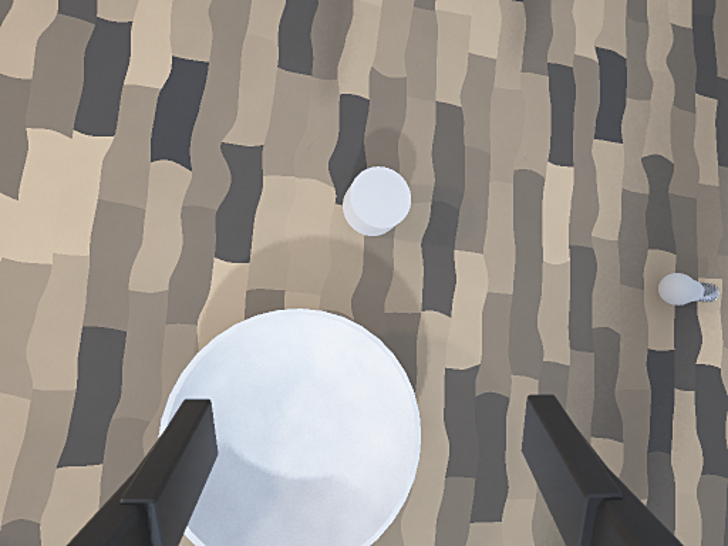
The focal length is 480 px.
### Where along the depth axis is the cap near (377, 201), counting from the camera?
Its depth is about 11 inches.

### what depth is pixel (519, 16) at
That's 13.7 inches.

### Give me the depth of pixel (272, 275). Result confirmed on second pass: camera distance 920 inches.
About 11.2 inches, going by the photo. Is 920 inches a typo?

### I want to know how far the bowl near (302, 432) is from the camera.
Around 10.8 inches.

